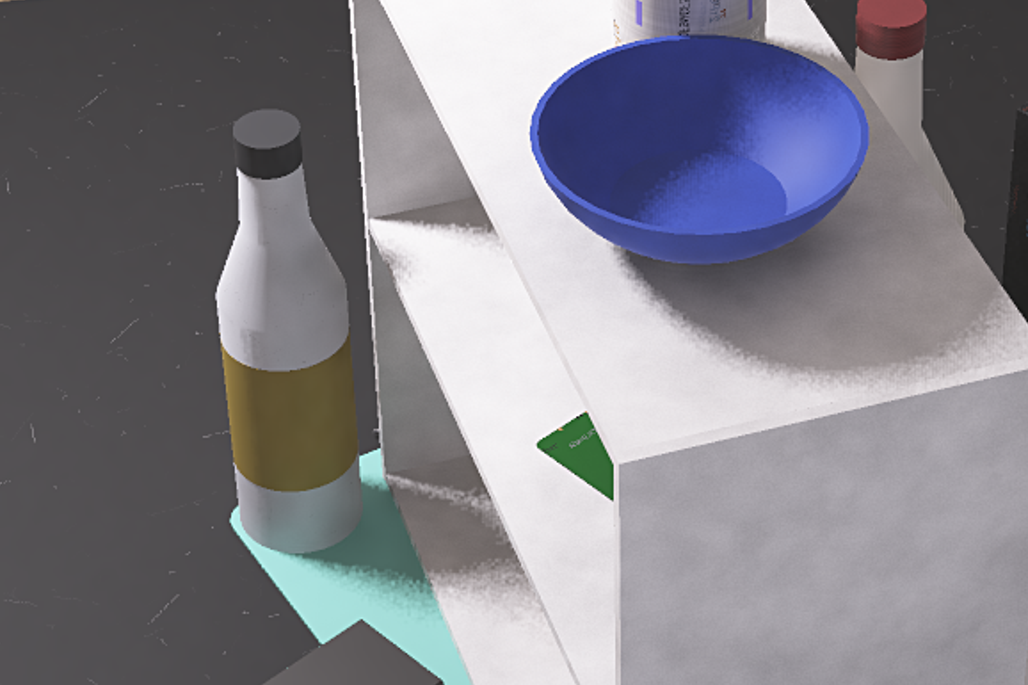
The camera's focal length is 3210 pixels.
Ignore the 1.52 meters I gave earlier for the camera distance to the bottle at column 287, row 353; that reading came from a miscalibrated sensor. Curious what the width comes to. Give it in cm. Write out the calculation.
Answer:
Distance from the camera ~ 148.0 cm
Edge pixels: (221, 336), (347, 325)
Apparent size = sqrt((347 - 221)**2 + (336 - 325)**2) = 126 px
True size = distance from the camera * apparent size / focal length = 148.0 * 126 / 3210 = 5.8 cm
